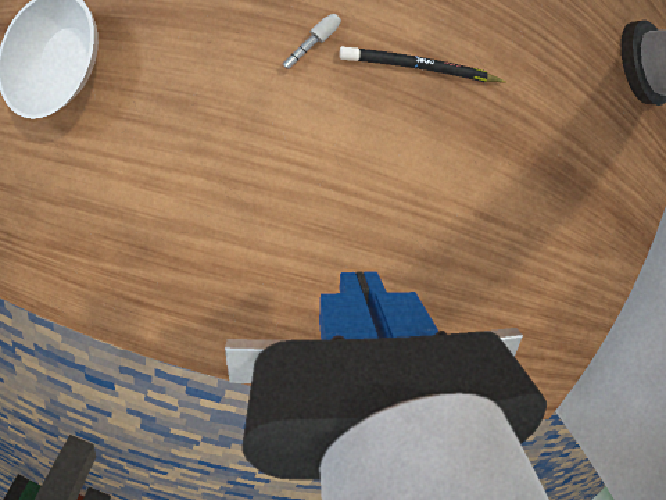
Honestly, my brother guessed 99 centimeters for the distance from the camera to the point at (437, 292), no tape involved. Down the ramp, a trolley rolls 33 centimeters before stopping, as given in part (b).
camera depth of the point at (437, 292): 28.4 centimeters
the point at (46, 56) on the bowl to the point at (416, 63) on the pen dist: 28 centimeters
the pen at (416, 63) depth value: 20.8 centimeters
